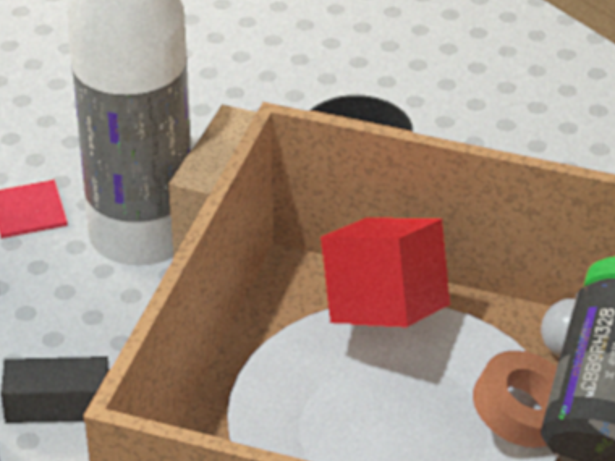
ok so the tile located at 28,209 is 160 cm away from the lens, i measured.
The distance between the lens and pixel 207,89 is 172 cm.
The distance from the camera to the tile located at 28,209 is 160 cm.
